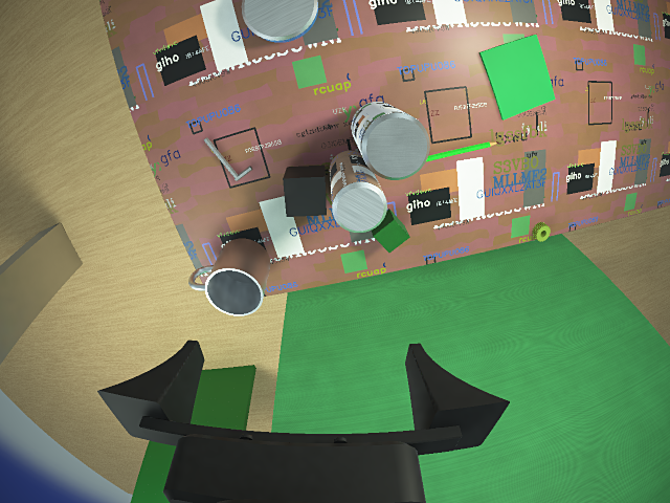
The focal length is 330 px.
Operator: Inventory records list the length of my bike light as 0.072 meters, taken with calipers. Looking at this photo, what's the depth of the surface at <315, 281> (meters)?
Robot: 0.516 meters
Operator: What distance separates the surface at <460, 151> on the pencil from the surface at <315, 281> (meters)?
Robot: 0.288 meters
